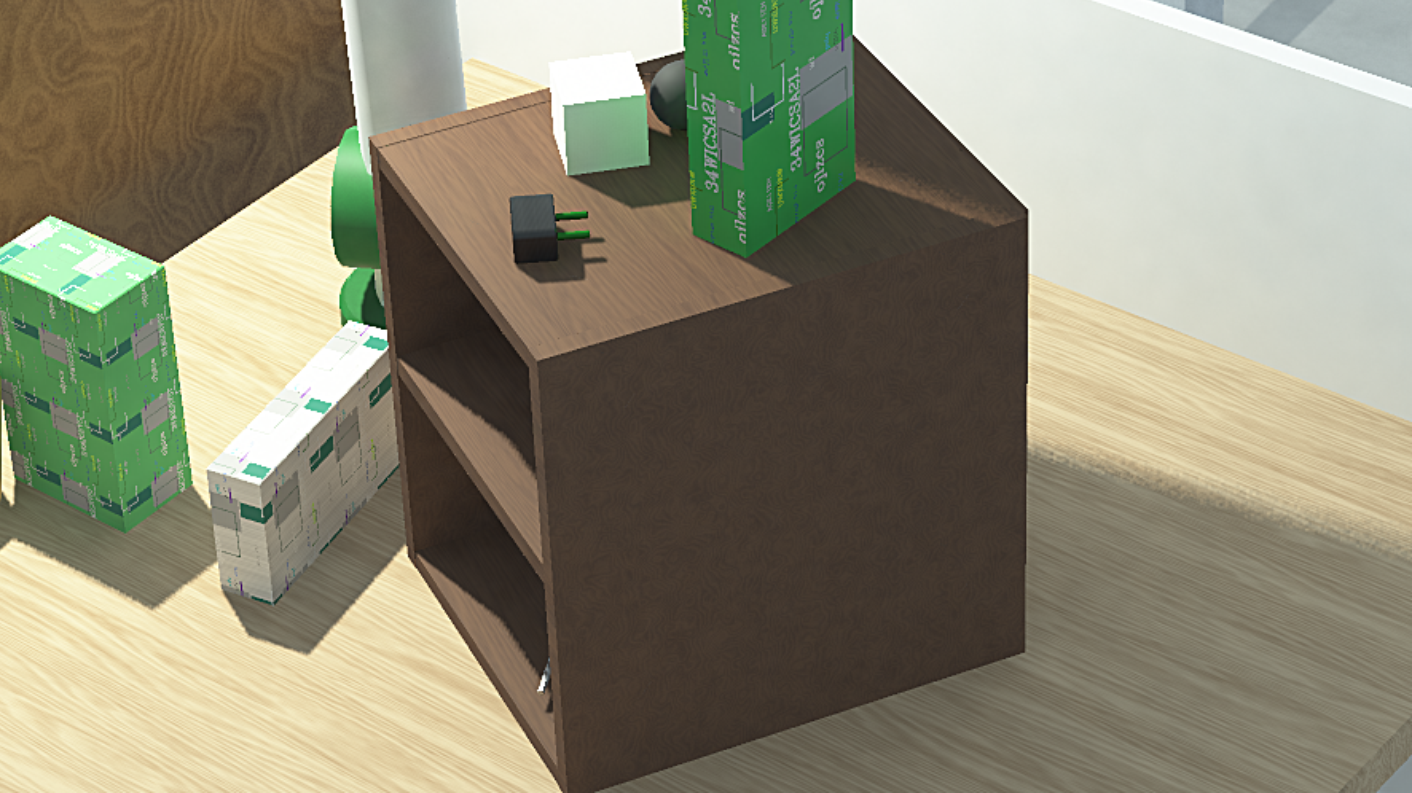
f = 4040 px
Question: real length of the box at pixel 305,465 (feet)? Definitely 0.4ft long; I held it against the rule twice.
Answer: 0.4

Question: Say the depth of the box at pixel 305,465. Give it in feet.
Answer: 5.9

